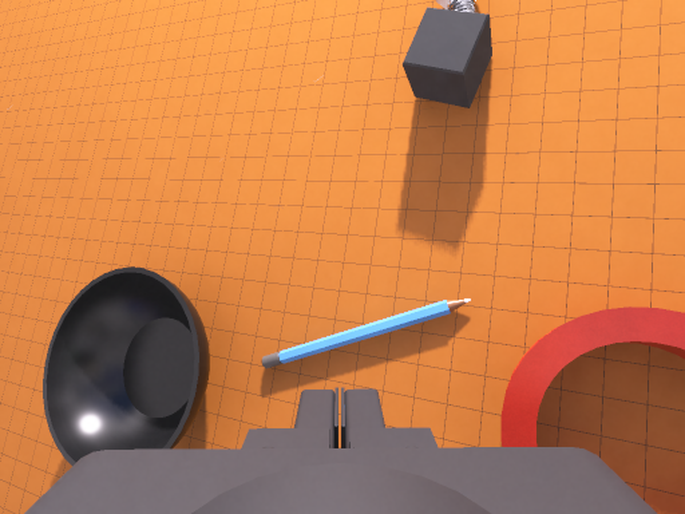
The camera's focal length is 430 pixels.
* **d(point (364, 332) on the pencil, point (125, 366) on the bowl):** 16.5 cm
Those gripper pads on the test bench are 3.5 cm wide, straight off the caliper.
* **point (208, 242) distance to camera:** 27.8 cm
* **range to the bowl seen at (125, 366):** 27.7 cm
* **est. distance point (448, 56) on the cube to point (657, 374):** 16.8 cm
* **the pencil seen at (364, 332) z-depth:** 22 cm
